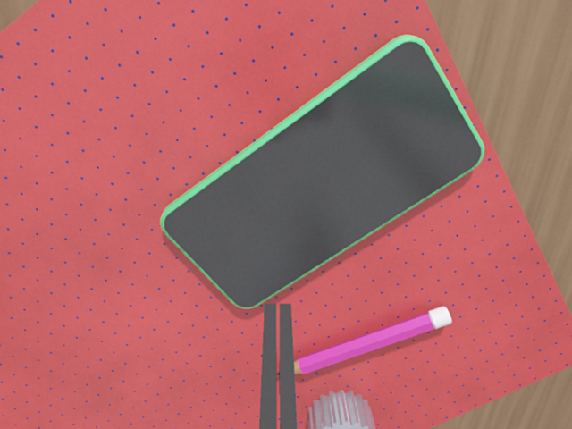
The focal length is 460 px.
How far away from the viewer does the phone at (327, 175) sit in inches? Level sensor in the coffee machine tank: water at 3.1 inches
Approx. 8.4 inches

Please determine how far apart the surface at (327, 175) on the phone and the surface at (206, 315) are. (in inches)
Approx. 4.2 inches

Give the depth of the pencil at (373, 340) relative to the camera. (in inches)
Approx. 10.1 inches

